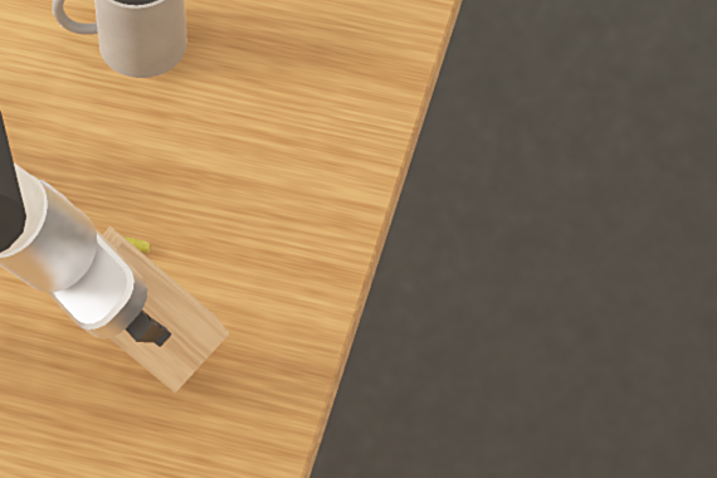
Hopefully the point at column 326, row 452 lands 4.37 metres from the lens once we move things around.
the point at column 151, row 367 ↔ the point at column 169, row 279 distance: 0.07 metres
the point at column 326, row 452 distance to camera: 3.33 metres
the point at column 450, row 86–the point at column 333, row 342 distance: 1.24 metres
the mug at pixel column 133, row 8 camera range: 2.49 metres
